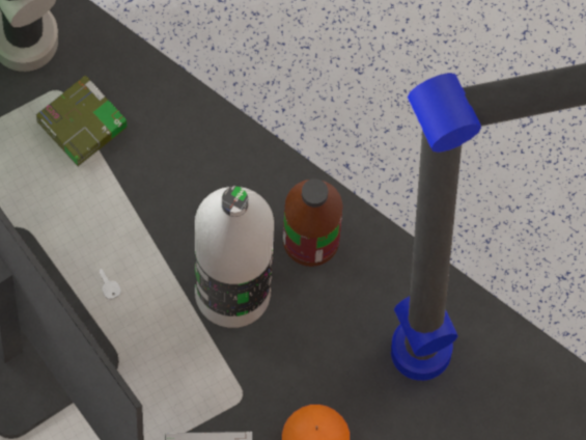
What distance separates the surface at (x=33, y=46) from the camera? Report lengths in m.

approx. 4.66 meters

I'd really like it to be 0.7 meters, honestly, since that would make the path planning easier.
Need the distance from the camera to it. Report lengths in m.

approx. 4.66 meters

